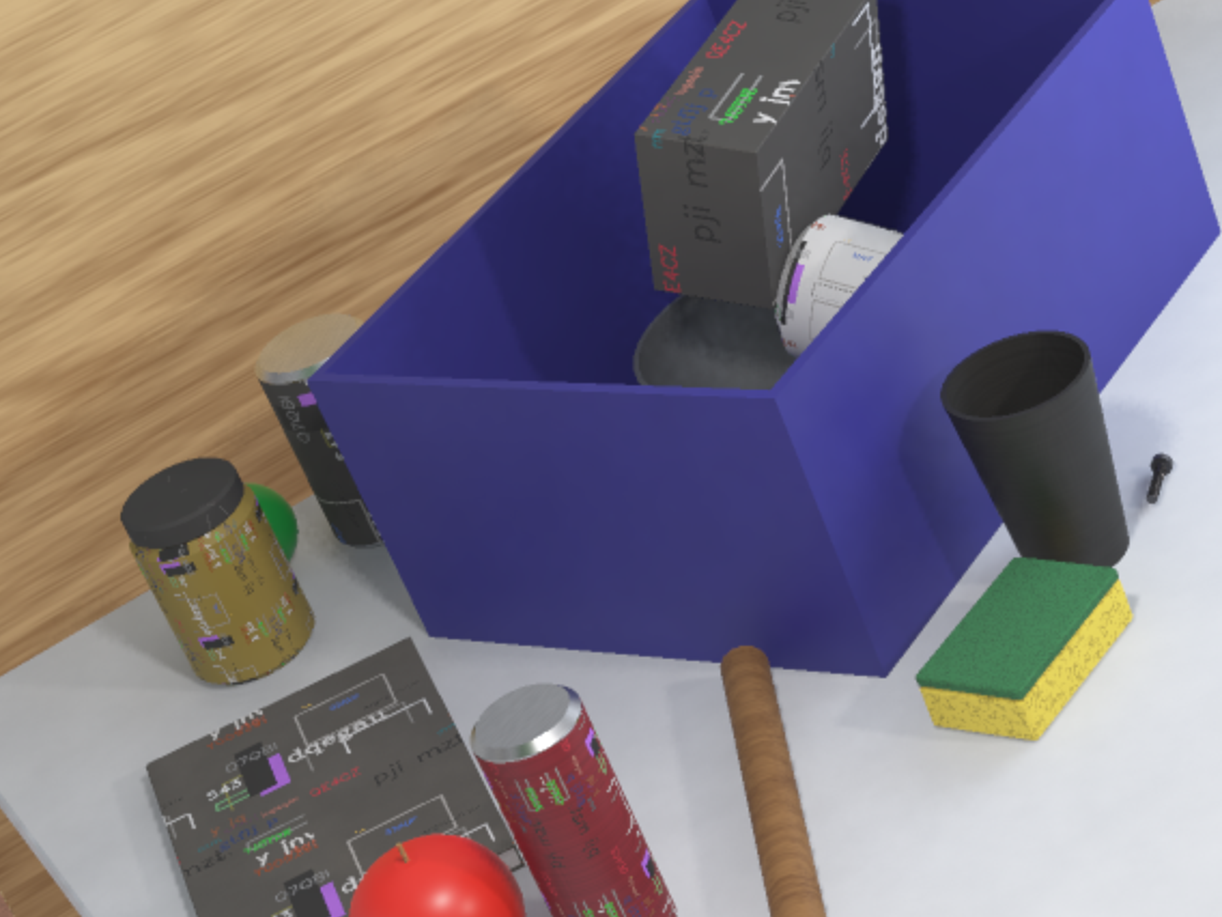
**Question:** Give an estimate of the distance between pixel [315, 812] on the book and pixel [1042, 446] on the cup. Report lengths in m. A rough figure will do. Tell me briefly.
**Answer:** They're about 0.4 m apart.

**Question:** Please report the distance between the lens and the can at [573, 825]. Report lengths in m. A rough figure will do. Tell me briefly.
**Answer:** Somewhere near 1.6 m.

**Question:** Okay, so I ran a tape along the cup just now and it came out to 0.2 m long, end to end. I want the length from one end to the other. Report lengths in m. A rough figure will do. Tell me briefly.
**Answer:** 0.2 m, going by the figure you gave.

